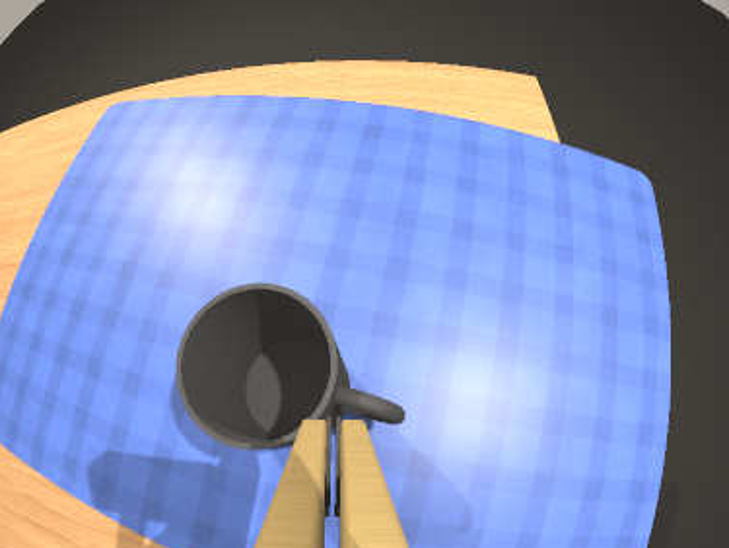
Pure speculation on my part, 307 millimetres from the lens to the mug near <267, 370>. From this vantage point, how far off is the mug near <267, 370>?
I'd estimate 263 millimetres.
